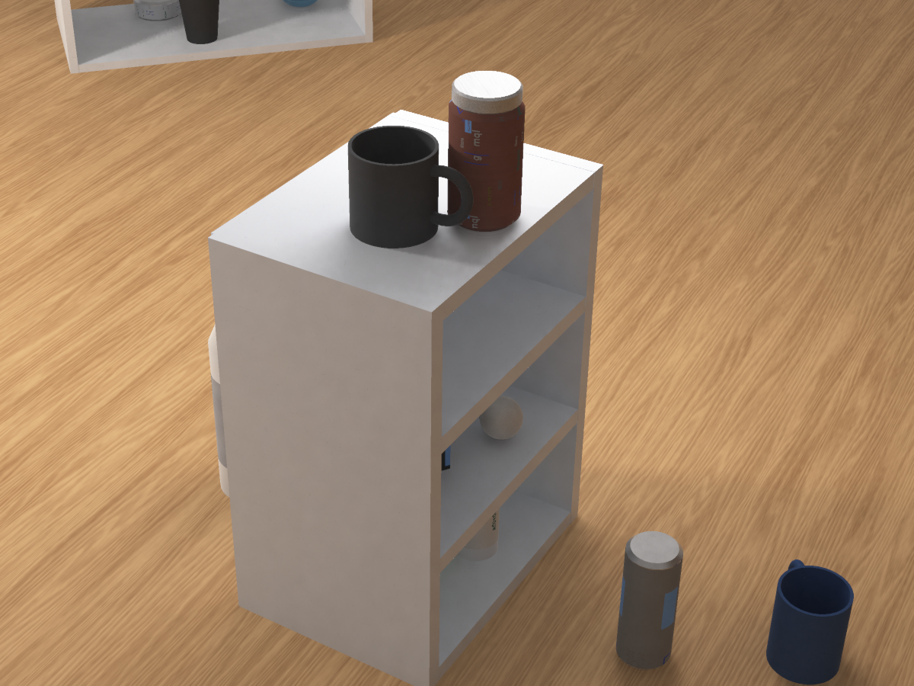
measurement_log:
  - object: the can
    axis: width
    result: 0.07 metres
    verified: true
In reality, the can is 0.07 metres wide.
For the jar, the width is 0.09 metres.
